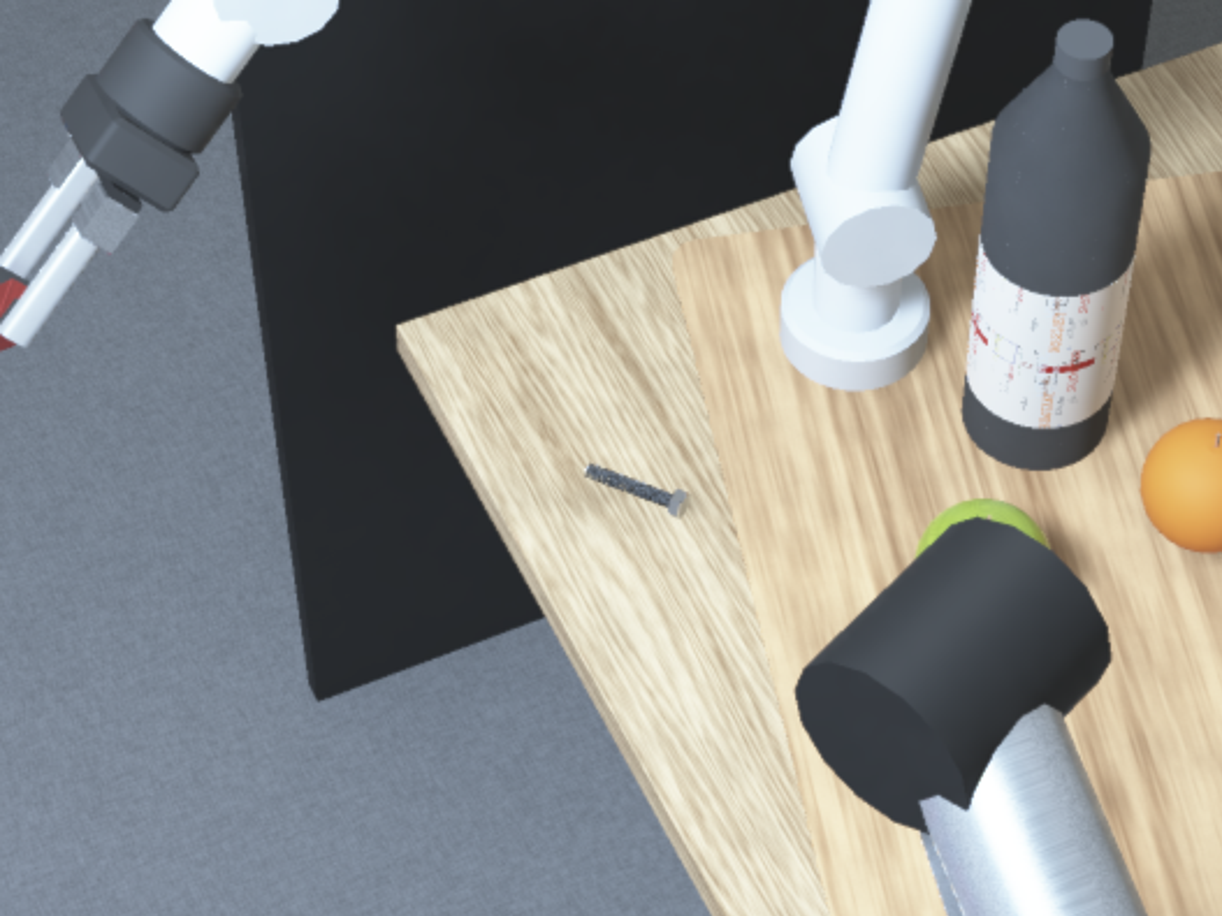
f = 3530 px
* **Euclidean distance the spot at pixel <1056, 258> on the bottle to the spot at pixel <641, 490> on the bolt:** 0.29 meters
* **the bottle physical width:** 0.09 meters
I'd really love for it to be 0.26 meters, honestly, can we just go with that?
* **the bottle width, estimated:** 0.09 meters
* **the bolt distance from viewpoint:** 2.06 meters
